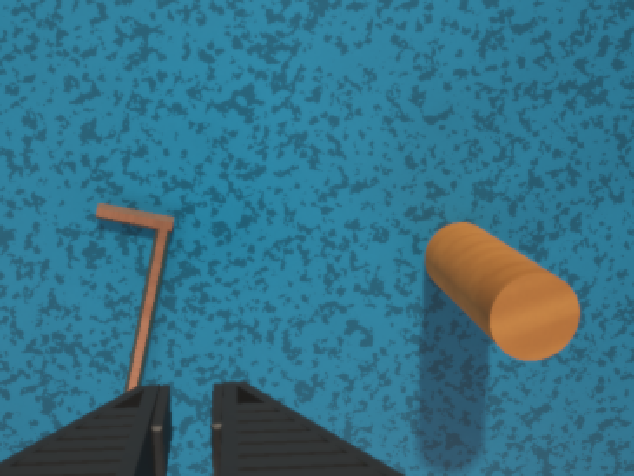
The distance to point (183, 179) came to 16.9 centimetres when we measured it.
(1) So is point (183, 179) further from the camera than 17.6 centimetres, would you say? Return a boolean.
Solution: false
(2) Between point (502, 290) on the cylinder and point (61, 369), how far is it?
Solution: Straight line: 11.1 centimetres.
